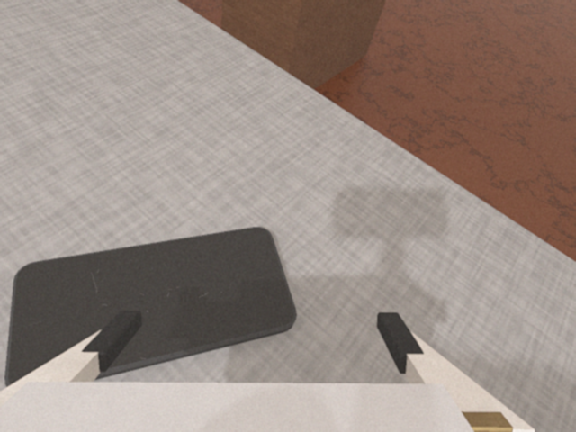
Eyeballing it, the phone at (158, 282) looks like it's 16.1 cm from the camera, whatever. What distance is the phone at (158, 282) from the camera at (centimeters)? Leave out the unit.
21
